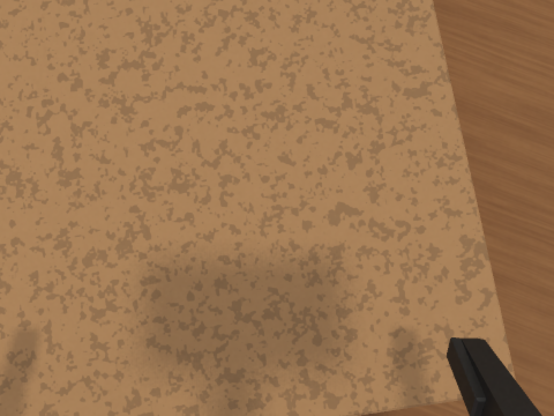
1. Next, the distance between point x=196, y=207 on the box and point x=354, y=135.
0.06 metres
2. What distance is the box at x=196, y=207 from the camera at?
0.18 metres
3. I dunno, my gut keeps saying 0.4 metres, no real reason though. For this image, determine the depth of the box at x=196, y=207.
0.18 metres
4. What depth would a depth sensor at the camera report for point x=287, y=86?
0.18 metres
